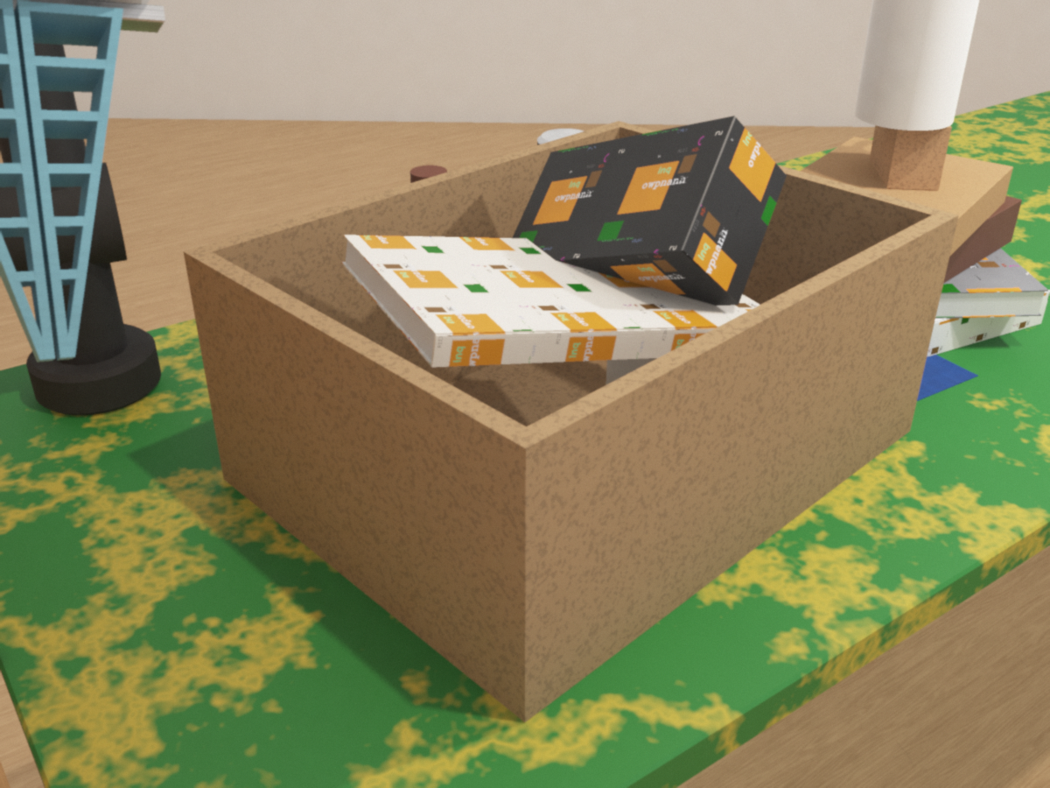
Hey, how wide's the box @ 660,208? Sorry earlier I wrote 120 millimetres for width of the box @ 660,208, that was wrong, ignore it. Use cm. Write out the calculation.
Depth: about 66.7 cm
Endpoints: (628, 280), (671, 128)
Size in the image = sqrt((671 - 628)^2 + (280 - 128)^2) = 158 px
Focal length: about 1050 px
Real size = depth * size in the image / focal length = 66.7 * 158 / 1050 = 10.0 cm
